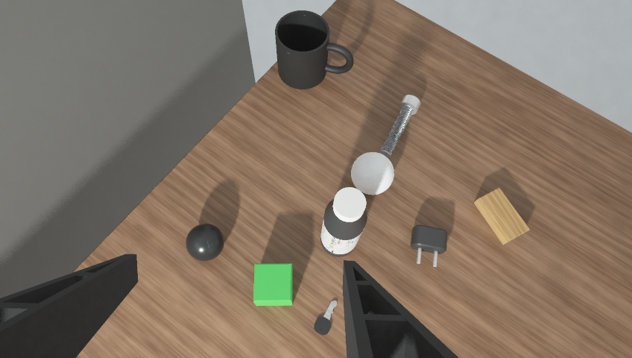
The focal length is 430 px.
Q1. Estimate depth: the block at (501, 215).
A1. around 0.511m

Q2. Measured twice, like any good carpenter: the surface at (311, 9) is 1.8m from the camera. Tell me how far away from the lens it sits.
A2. 1.8m

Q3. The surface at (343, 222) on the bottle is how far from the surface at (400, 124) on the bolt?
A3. around 0.205m

